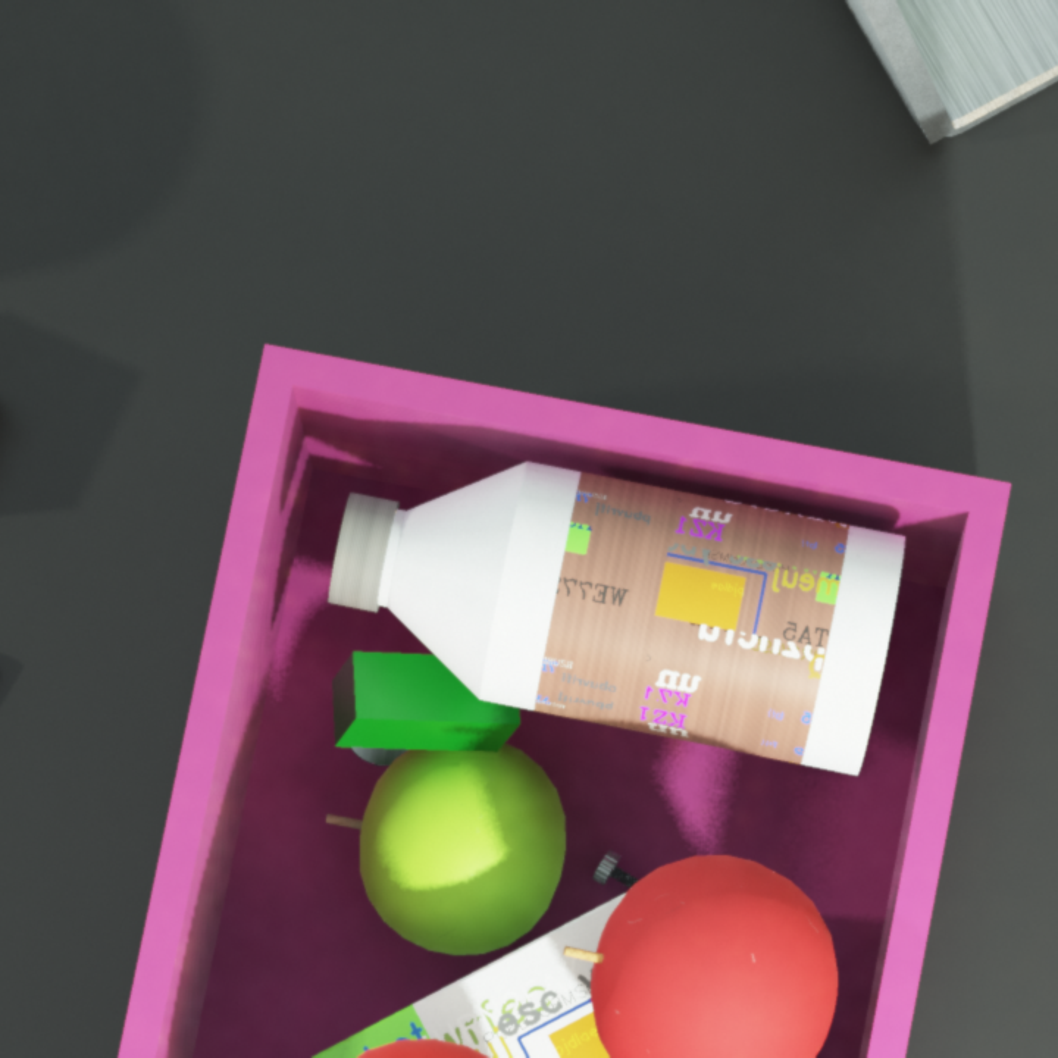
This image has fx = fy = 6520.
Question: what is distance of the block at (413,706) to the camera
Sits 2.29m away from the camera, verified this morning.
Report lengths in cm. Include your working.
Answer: Distance = 229.0 cm (from the question)
So the depth is 229.0 cm.
